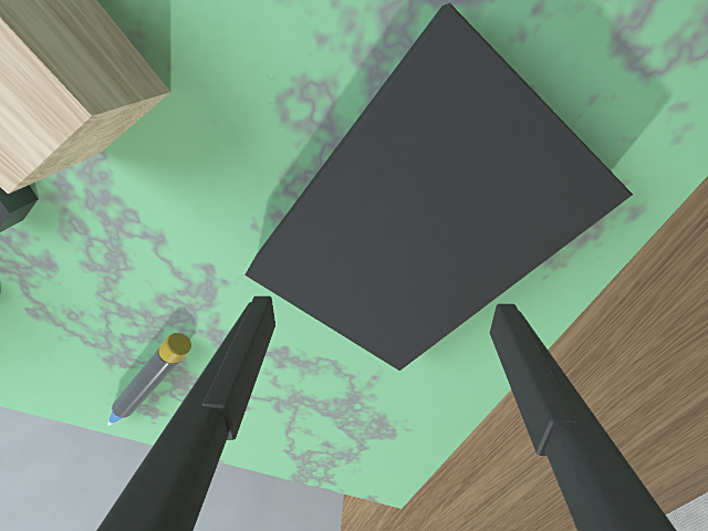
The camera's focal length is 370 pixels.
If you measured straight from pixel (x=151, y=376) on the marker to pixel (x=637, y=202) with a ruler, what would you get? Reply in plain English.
Between pixel (x=151, y=376) on the marker and pixel (x=637, y=202), the distance is 12.9 inches.

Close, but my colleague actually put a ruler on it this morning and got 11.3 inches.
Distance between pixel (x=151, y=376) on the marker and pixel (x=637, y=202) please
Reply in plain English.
Pixel (x=151, y=376) on the marker and pixel (x=637, y=202) are 11.3 inches apart.

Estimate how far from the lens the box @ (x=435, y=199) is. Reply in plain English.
The distance from the camera to the box @ (x=435, y=199) is 6 inches.

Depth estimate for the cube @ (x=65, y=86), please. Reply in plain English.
The depth at the cube @ (x=65, y=86) is 4.4 inches.

